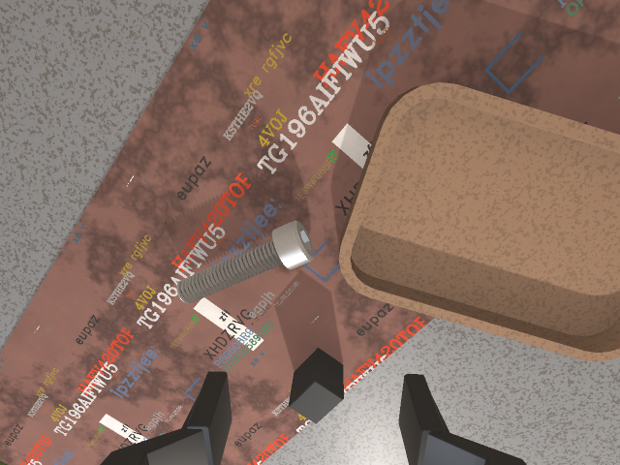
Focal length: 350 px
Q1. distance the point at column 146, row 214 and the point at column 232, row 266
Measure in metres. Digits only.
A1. 0.08

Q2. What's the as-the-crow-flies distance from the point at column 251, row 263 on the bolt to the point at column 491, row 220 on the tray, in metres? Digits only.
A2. 0.17

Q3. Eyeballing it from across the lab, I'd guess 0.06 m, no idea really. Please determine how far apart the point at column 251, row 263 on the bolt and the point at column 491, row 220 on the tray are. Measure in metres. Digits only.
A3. 0.17

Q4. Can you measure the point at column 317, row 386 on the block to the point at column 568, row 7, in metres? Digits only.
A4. 0.29

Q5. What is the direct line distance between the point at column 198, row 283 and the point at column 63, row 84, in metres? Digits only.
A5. 0.16

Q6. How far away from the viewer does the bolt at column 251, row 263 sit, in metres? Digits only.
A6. 0.25

